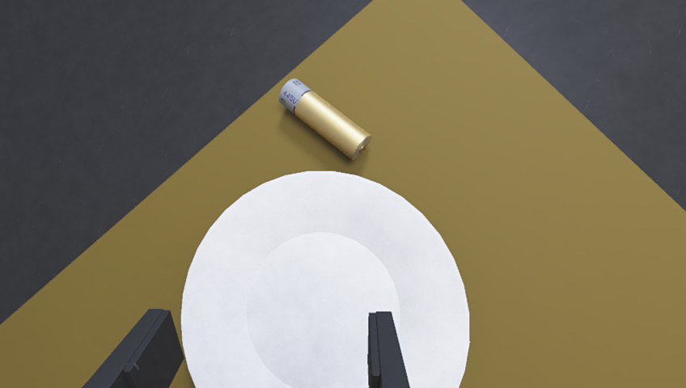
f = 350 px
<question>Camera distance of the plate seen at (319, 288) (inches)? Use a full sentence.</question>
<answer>The camera is separated from the plate seen at (319, 288) by 9.5 inches.</answer>
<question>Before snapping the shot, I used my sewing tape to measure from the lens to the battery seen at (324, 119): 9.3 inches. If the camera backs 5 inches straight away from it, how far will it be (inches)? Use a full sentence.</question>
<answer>That comes to 14.3 inches.</answer>
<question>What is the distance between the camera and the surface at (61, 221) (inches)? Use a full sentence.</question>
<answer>In camera coordinates, the surface at (61, 221) has a depth of 49.3 inches.</answer>
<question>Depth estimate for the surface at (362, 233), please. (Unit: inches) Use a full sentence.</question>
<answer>The camera is separated from the surface at (362, 233) by 9.3 inches.</answer>
